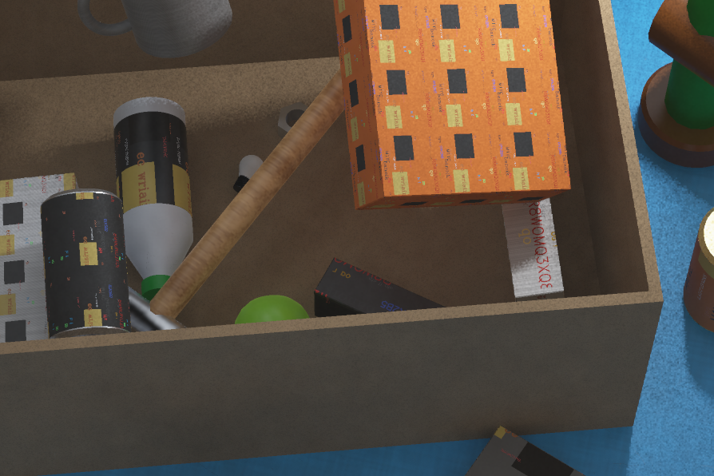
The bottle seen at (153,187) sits 6.6 feet from the camera.
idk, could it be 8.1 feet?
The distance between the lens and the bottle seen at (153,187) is 6.6 feet.
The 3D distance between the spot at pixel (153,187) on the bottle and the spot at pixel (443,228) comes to 0.8 feet.
